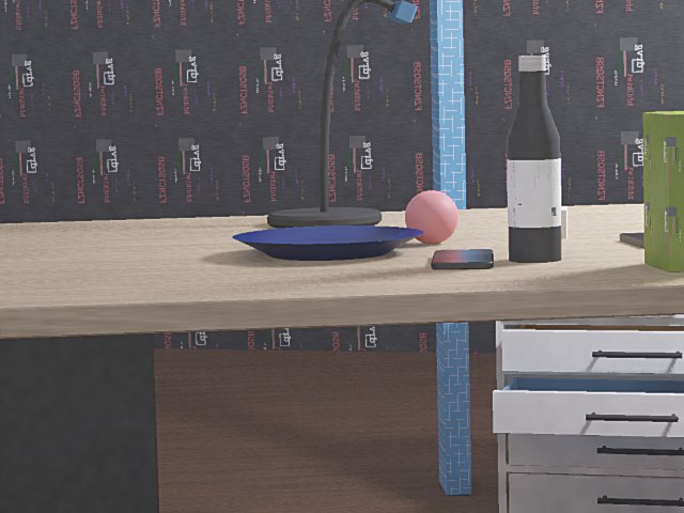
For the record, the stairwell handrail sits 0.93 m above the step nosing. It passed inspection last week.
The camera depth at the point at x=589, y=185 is 5.47 m.
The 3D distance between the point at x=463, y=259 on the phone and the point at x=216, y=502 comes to 1.79 m.
